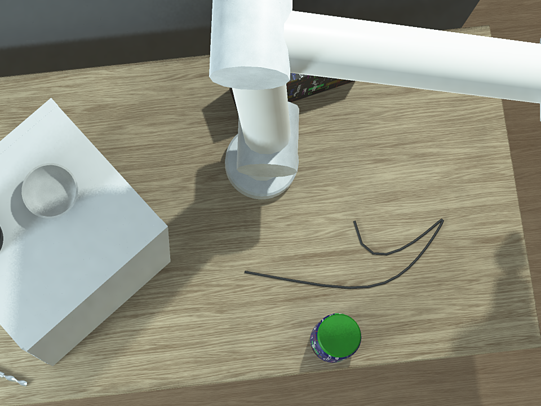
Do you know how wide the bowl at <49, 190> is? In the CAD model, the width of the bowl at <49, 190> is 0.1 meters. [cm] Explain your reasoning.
Actual span = 10.0 cm (your figure)
No estimate is needed, so the answer is 10.0 cm.
